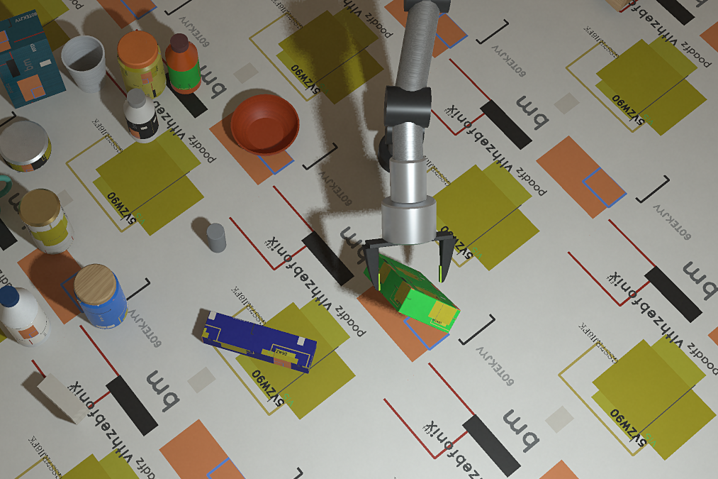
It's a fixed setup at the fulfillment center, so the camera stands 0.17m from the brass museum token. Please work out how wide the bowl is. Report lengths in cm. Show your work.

Depth ≈ 180.5 cm
Edge pixels: (231, 125), (299, 125)
Size in the image = 299 − 231 = 68 px
Focal length ≈ 1050 px
True size = depth × size in the image / focal length = 180.5 × 68 / 1050 = 11.7 cm
